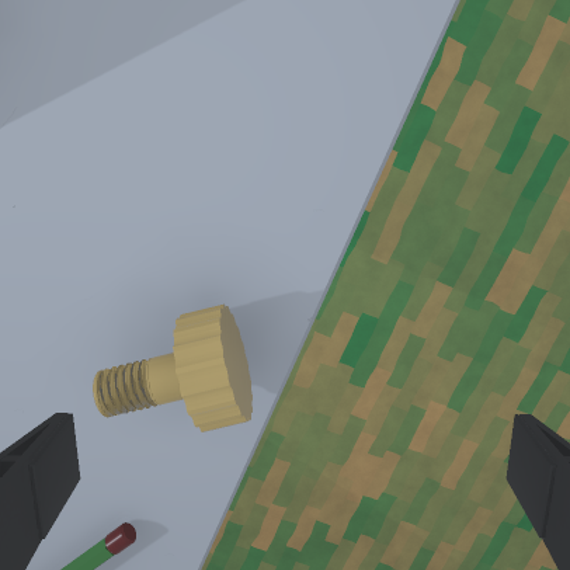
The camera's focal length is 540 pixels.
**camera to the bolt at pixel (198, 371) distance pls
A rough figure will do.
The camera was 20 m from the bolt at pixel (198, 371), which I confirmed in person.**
About 20 cm, going by the photo. Is 20 m a typo?

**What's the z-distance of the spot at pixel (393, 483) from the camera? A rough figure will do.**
139 cm

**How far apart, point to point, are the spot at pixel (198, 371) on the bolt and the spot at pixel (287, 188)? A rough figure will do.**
8 cm

